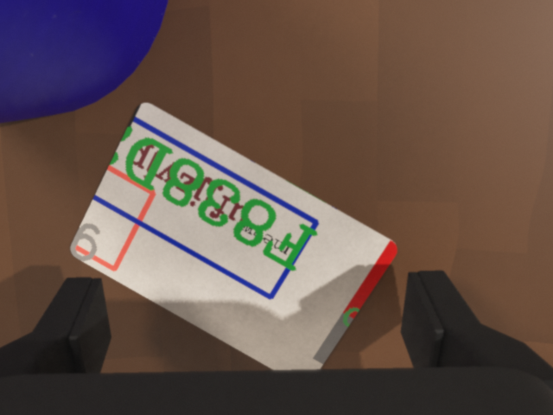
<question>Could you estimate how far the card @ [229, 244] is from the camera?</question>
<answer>17 cm</answer>
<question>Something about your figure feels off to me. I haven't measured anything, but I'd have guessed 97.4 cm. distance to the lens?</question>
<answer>17 cm</answer>
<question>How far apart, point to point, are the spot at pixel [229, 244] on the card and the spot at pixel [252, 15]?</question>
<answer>6.5 cm</answer>
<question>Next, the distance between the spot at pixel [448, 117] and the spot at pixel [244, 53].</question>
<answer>5.8 cm</answer>
